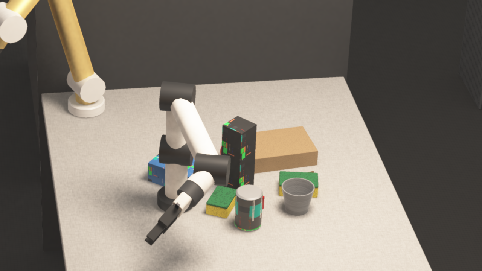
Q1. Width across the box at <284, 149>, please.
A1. Roughly 0.18 meters.

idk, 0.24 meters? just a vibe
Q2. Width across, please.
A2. Around 0.18 meters across.

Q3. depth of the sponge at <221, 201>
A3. Looks like 4.5 meters.

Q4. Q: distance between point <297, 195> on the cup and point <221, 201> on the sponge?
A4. Straight line: 0.21 meters.

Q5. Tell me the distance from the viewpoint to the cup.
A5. It's roughly 4.47 meters from the lens.

